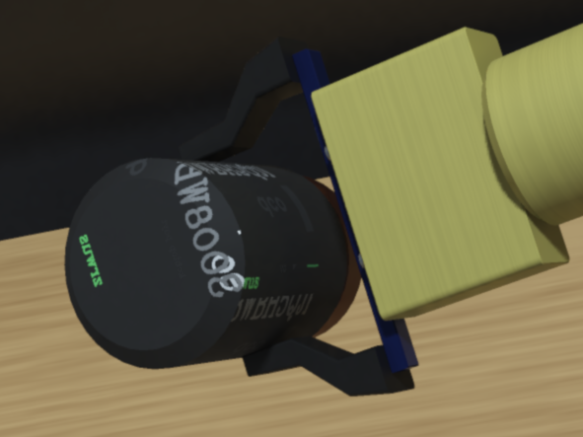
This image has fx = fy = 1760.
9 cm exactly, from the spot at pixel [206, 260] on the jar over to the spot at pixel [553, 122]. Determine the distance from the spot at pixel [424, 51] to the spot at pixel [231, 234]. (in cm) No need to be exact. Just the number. 7
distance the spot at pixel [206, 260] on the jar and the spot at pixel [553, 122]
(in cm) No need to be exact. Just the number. 9
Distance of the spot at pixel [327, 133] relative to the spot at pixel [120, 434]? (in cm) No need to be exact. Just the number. 36
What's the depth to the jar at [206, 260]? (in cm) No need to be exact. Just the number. 43
